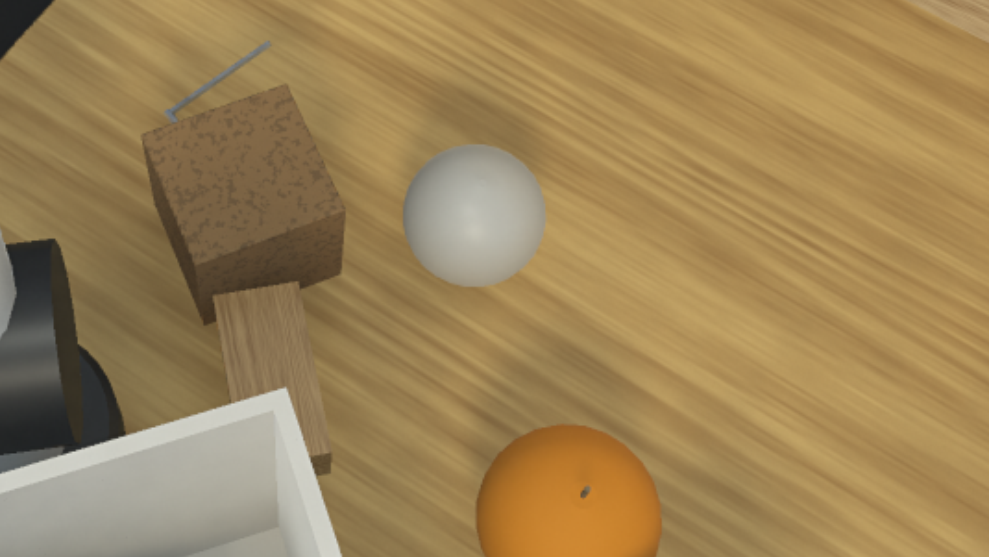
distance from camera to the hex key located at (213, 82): 73.9 centimetres
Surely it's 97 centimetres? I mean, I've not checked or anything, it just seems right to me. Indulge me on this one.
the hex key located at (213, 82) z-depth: 73.9 centimetres
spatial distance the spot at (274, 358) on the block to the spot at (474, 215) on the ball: 10.9 centimetres
